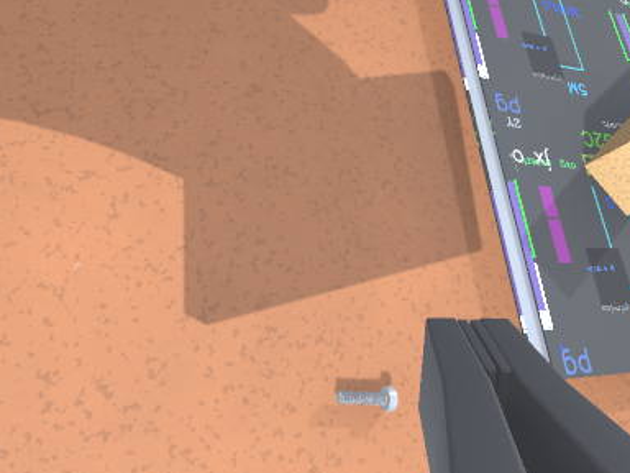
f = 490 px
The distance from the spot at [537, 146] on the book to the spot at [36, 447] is 22 cm.
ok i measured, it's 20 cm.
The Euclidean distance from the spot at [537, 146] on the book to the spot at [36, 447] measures 20 cm.
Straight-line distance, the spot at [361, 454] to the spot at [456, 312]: 6 cm.
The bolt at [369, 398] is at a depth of 15 cm.
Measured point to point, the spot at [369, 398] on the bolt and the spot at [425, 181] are 8 cm apart.
